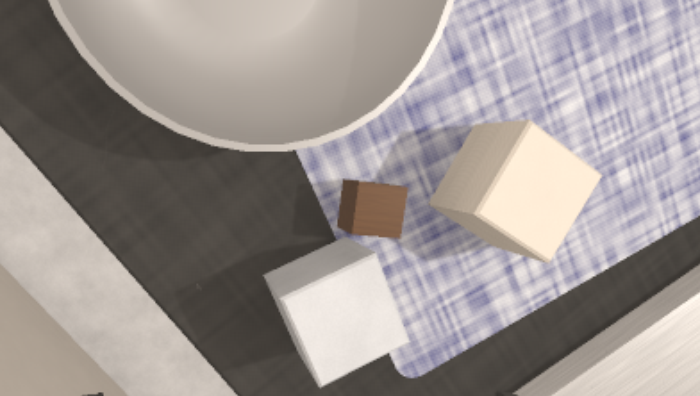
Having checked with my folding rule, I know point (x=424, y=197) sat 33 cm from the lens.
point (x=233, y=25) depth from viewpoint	28.2 cm
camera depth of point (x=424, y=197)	33 cm
